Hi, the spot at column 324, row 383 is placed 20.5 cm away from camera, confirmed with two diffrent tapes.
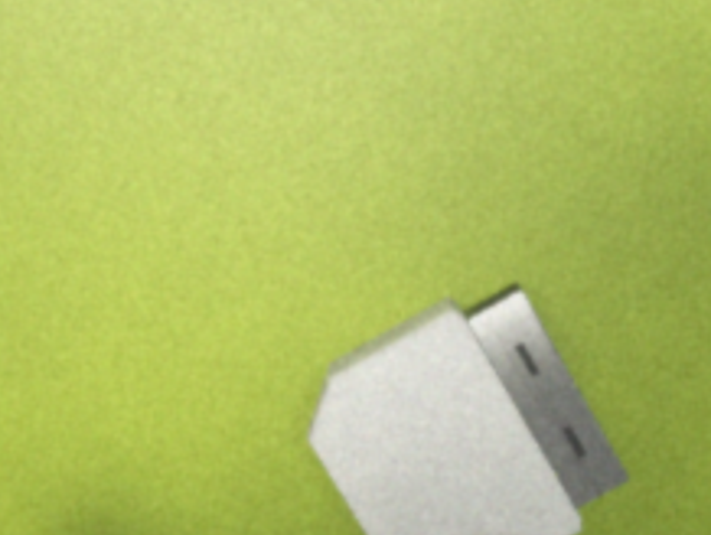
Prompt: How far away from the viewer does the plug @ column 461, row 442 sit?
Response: The camera is separated from the plug @ column 461, row 442 by 20.2 cm.

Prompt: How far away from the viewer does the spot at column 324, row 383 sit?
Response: Seen from the camera, the spot at column 324, row 383 lies at a depth of 20.5 cm.

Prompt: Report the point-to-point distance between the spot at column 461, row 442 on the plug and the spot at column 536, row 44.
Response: Between the spot at column 461, row 442 on the plug and the spot at column 536, row 44, the distance is 6.4 cm.

